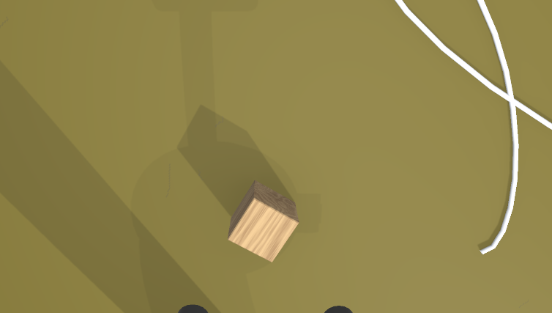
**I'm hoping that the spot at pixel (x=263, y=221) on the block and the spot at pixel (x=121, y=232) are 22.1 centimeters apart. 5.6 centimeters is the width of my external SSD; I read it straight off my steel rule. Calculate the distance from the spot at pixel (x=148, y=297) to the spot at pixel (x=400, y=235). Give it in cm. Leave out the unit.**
18.5

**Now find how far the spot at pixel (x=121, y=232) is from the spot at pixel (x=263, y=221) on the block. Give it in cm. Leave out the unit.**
10.3

